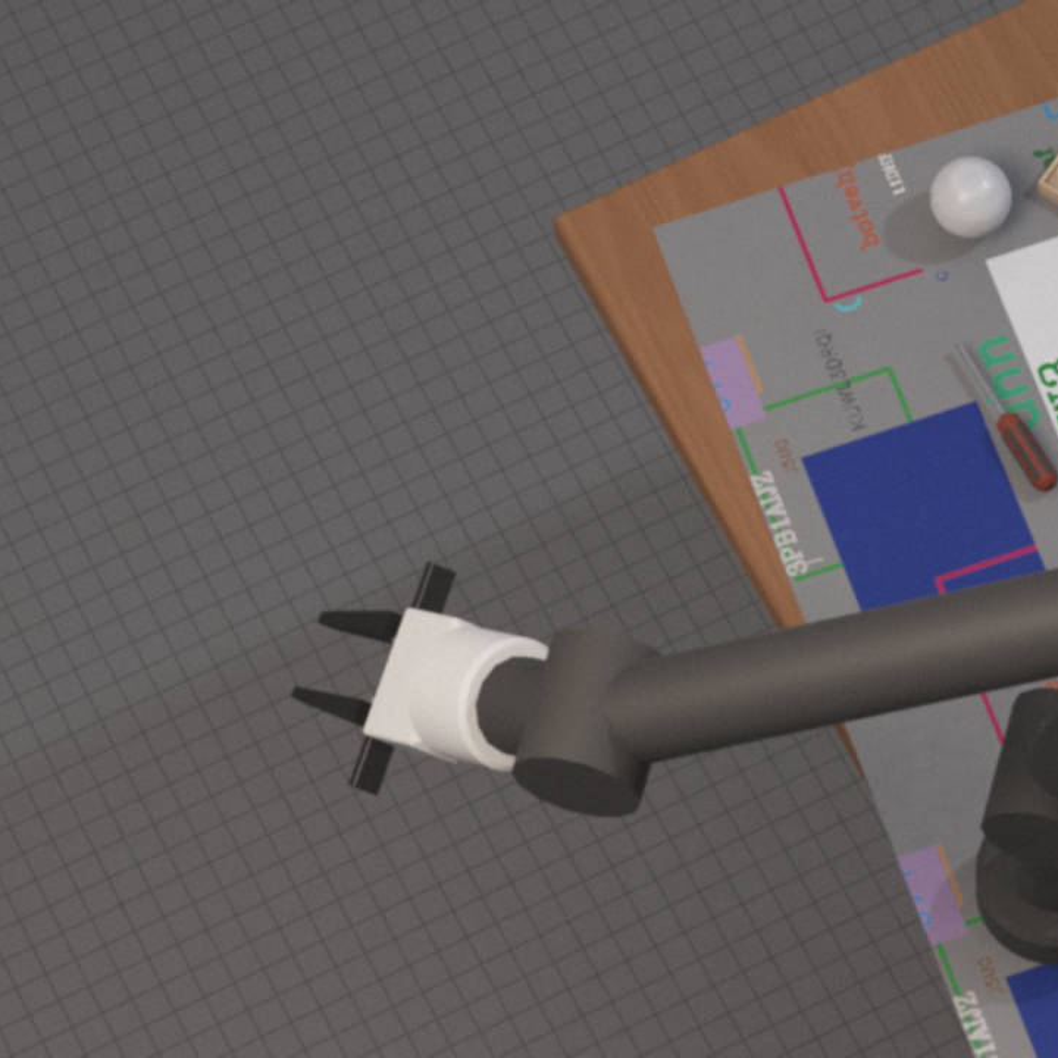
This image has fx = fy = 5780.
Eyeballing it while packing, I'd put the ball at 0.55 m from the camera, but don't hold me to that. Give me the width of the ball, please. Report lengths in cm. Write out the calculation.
Depth ~ 332.3 cm
Endpoints: (930, 197), (1010, 197)
Size in pixels = 1010 - 930 = 80 px
Physical size = depth * size in pixels / focal length = 332.3 * 80 / 5780 = 4.6 cm
